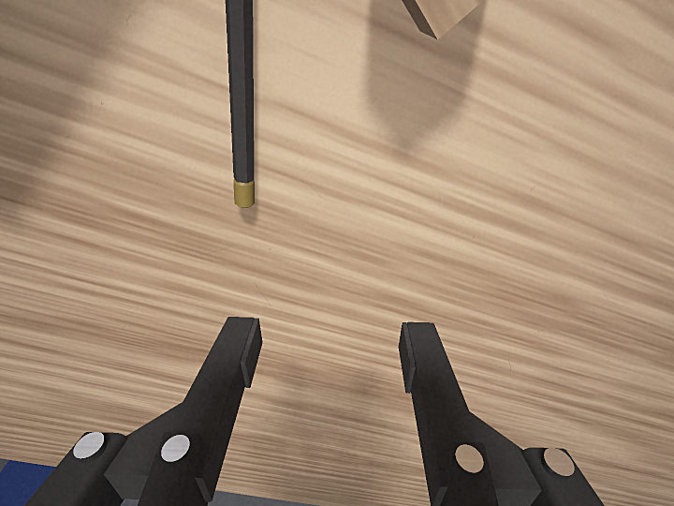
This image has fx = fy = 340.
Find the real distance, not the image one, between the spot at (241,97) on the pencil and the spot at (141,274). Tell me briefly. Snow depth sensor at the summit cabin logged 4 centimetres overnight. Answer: That's roughly 11 centimetres.
